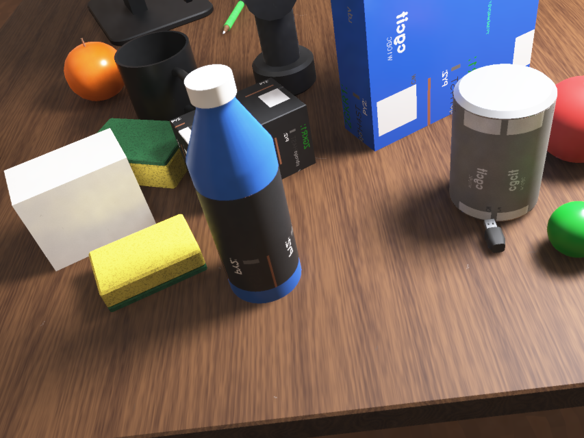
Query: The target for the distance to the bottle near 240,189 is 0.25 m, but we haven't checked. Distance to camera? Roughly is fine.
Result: 0.37 m
